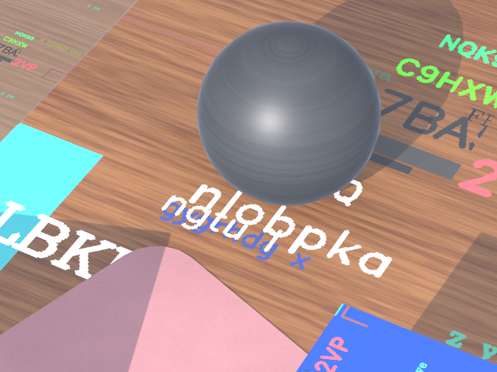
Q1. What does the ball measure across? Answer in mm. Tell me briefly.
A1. Looks like 55 millimetres.

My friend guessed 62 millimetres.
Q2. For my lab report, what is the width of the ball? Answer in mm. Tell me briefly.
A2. I'd estimate 55 millimetres.

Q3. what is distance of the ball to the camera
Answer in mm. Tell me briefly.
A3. Approximately 515 millimetres.

